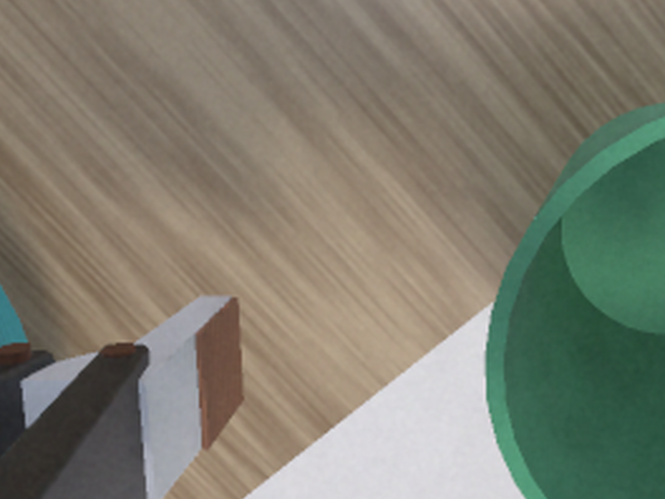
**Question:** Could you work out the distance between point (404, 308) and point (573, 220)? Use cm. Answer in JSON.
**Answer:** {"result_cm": 5}

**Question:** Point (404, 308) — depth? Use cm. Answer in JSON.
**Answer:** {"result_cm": 22}

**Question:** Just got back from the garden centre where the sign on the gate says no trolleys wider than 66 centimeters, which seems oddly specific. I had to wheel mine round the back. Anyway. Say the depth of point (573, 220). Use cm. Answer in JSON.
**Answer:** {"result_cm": 20}

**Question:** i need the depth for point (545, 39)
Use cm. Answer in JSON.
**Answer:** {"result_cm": 19}

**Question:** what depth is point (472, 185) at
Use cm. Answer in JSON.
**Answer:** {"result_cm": 20}

